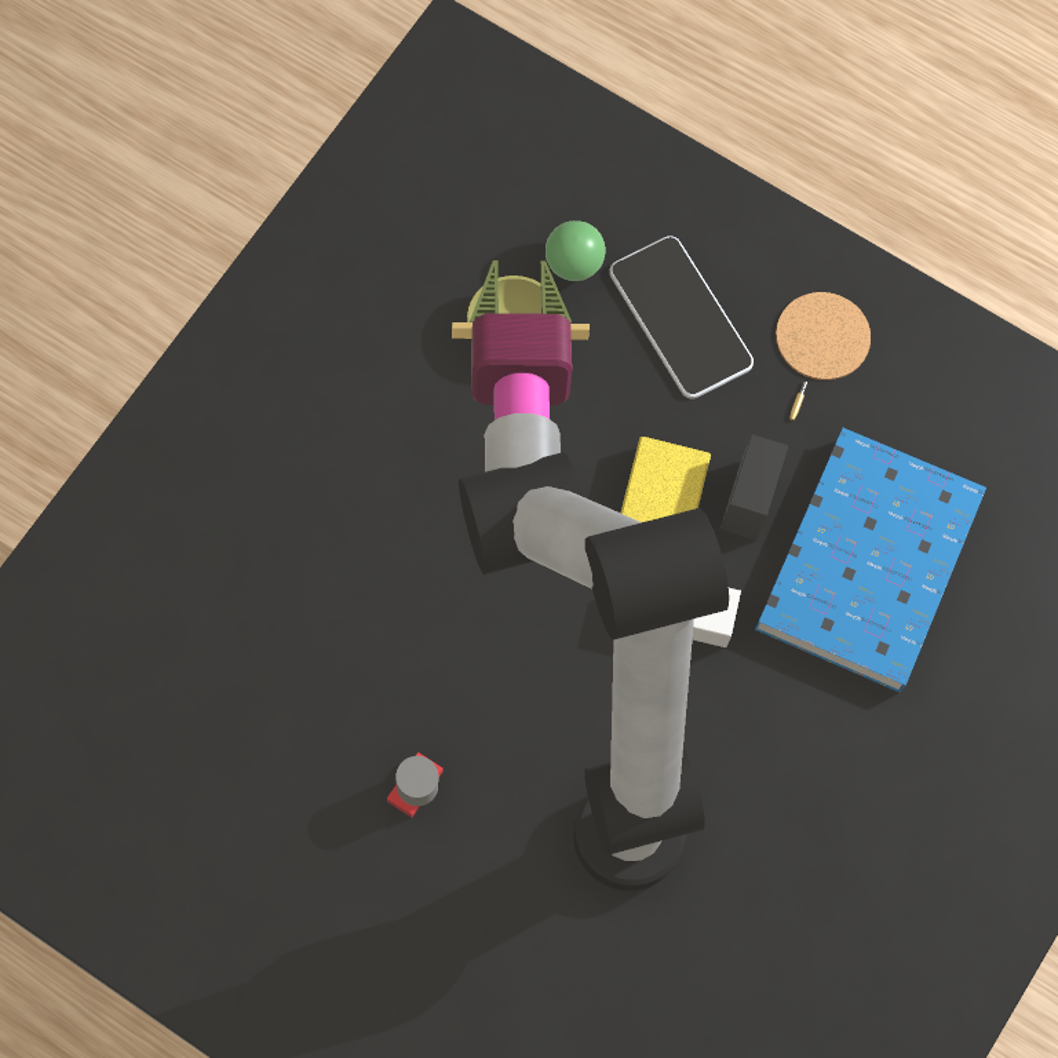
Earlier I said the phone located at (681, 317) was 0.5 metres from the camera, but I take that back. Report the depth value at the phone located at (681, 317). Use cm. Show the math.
True size ≈ 7.6 cm
Opposite edges: (647, 337), (714, 296)
Size in the image = √((714 − 647)² + (337 − 296)²) = 79 px
Focal length ≈ 2330 px
Distance = focal length × true size ÷ size in the image = 2330 × 7.6 ÷ 79 = 224.2 cm
